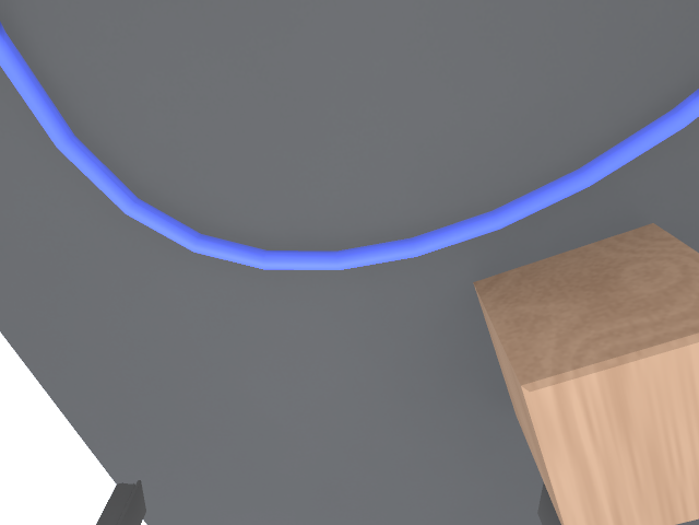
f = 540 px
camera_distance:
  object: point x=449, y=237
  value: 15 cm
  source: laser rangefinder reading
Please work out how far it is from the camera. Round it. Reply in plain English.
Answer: I'll go with the given 15 cm.
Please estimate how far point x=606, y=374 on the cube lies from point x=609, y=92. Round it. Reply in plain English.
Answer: 7 cm
